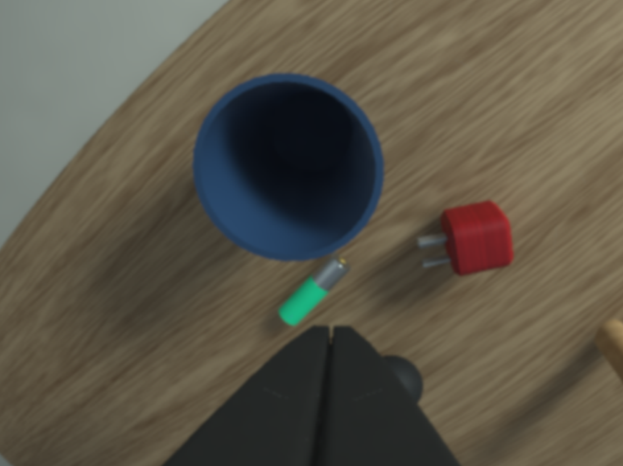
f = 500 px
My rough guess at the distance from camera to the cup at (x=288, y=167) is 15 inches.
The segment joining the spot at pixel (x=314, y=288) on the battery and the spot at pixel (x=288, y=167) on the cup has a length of 3 inches.
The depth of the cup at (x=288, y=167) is 10 inches.
